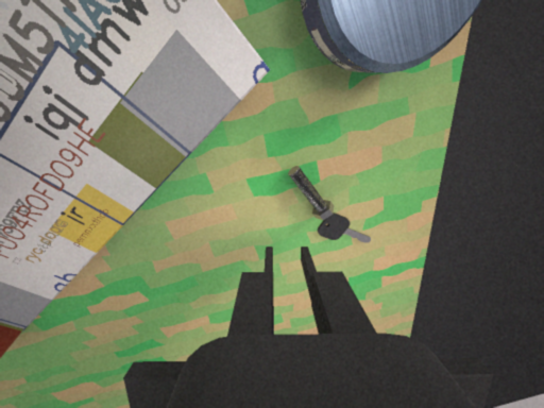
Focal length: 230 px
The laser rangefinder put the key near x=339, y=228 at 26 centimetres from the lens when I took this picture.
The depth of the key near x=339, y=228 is 26 centimetres.
